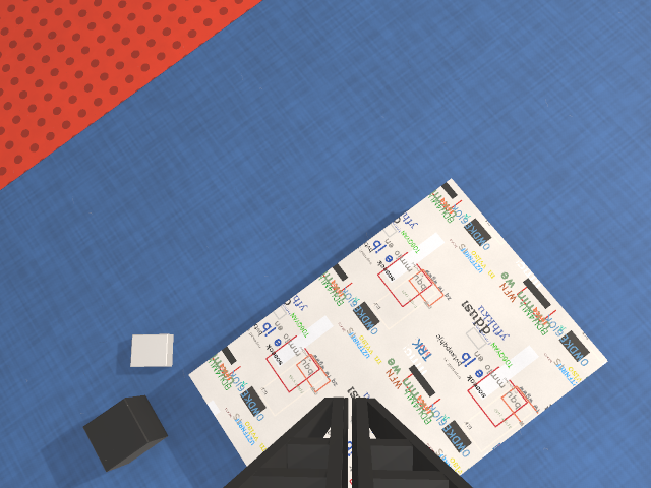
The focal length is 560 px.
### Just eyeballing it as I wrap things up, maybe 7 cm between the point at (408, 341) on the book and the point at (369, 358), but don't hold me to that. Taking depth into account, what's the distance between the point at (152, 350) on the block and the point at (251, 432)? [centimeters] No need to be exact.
10

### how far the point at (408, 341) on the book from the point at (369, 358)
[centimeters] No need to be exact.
3

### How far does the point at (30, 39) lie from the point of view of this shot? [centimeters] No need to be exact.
133

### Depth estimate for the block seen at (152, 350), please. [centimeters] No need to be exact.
42

